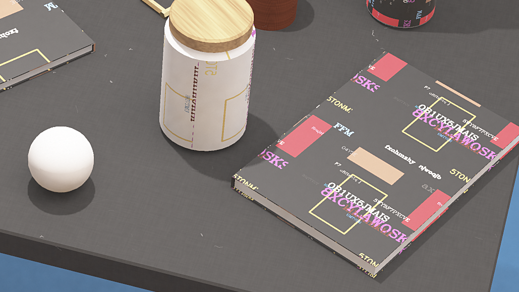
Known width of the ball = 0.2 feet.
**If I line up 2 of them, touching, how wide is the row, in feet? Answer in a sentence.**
Going by the figure you gave, it's 0.4 feet.

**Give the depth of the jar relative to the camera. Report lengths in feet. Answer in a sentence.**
The depth is 5.7 feet.

